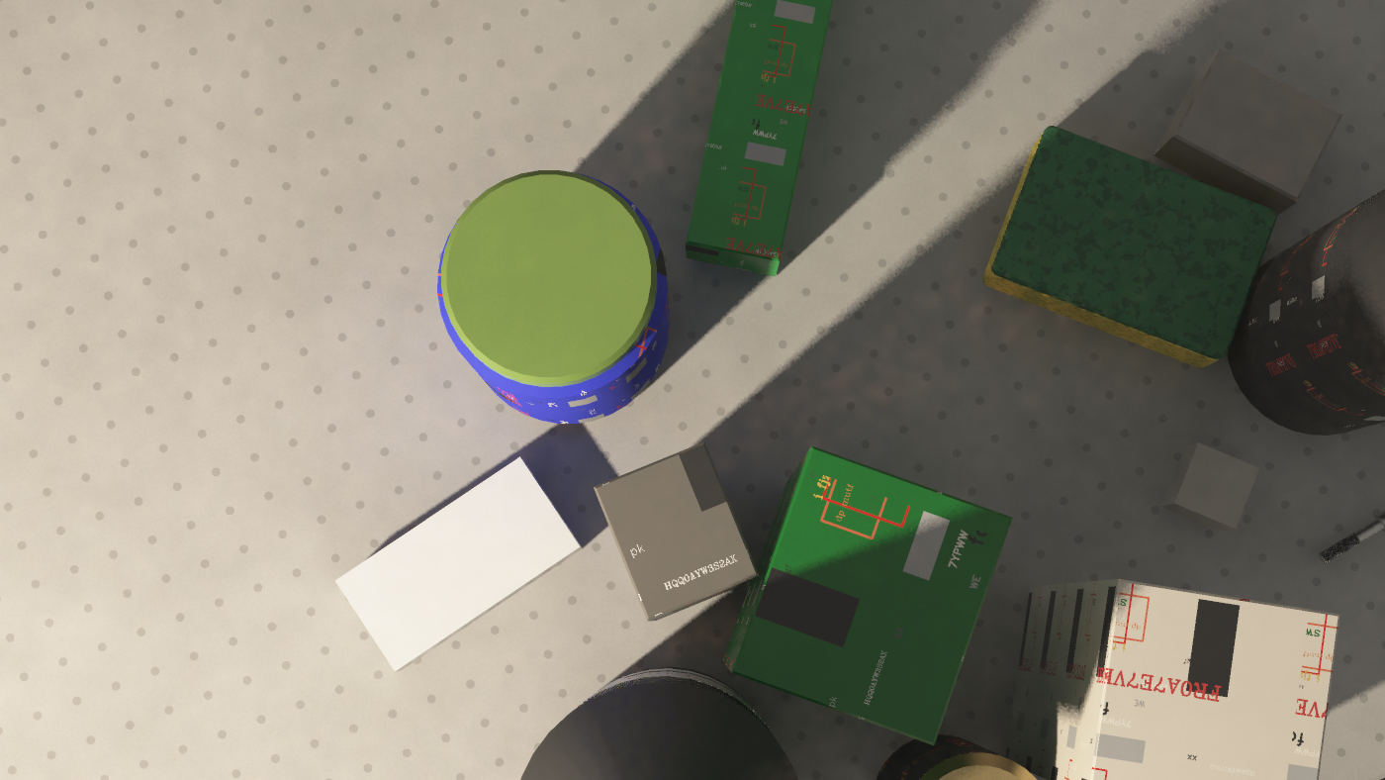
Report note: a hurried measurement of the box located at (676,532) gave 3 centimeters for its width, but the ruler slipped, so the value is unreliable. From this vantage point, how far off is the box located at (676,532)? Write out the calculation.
Real size ≈ 3.7 cm
Endpoints: (621, 555), (732, 509)
Size in the image = √((732 - 621)² + (555 - 509)²) = 120 px
Focal length ≈ 2380 px
Distance = focal length · real size / size in the image = 2380 · 3.7 / 120 = 73.4 cm
